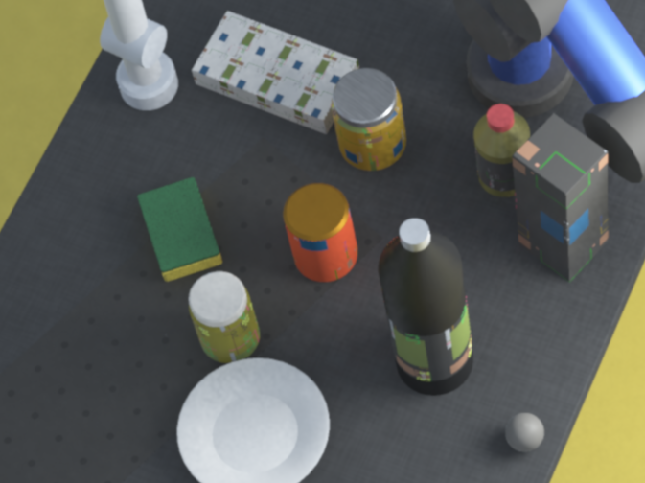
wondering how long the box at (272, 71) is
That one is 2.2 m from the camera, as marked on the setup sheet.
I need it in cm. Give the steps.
Depth ≈ 220.0 cm, as given
Endpoints: (207, 45), (331, 93)
Span in pixels = √((331 − 207)² + (93 − 45)²) = 133 px
Focal length ≈ 2430 px
Actual span = depth × span in pixels ÷ focal length = 220.0 × 133 ÷ 2430 = 12.0 cm
